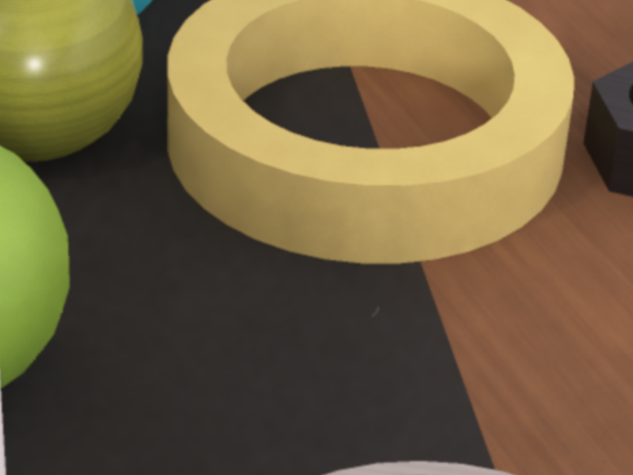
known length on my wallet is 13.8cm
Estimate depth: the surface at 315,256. 51.6cm
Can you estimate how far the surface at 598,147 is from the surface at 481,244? 5cm
